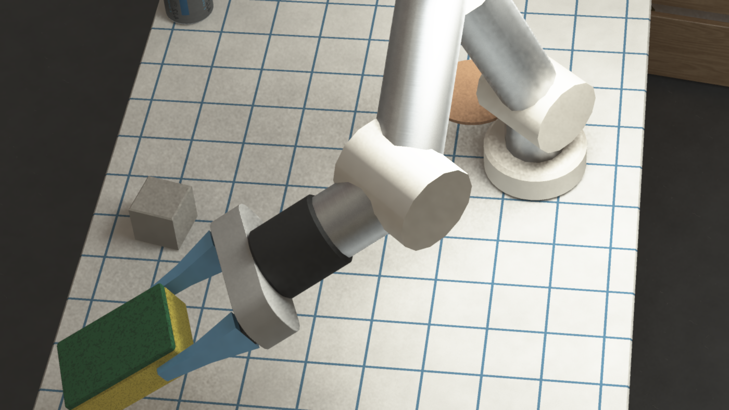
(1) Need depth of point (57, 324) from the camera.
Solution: 2.75 meters
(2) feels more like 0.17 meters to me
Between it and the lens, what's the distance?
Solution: 2.75 meters
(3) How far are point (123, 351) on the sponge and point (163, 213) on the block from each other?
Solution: 0.25 meters
